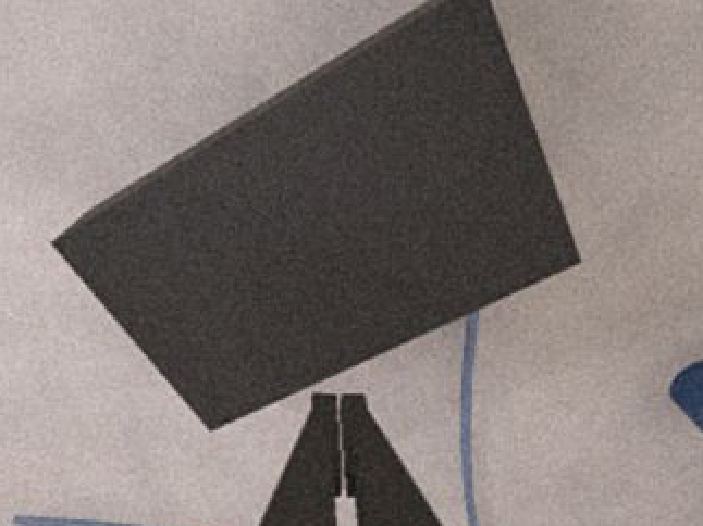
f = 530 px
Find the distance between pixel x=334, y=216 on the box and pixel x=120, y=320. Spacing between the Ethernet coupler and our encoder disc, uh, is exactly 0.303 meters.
roughly 0.113 meters
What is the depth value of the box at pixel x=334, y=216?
I'd estimate 0.232 meters.
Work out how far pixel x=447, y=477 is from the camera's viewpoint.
Depth: 0.363 meters.
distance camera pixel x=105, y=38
Approximately 0.241 meters.
